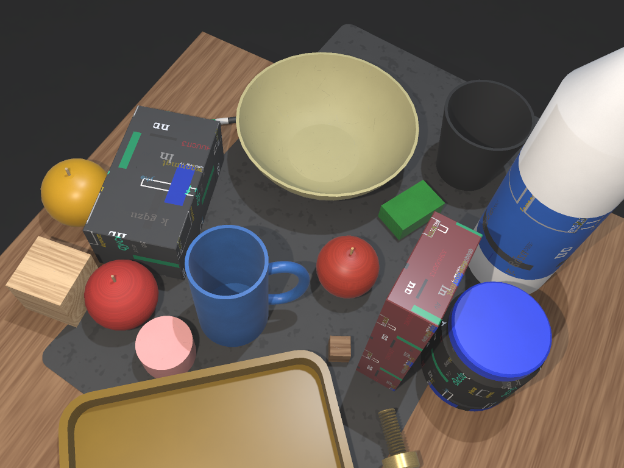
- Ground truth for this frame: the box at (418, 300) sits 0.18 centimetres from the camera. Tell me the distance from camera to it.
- I think there's been a mix-up: it looks like 42.6 centimetres, not 0.18 centimetres.
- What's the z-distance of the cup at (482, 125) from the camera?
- 67.7 centimetres
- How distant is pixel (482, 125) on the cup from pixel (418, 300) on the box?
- 32.1 centimetres
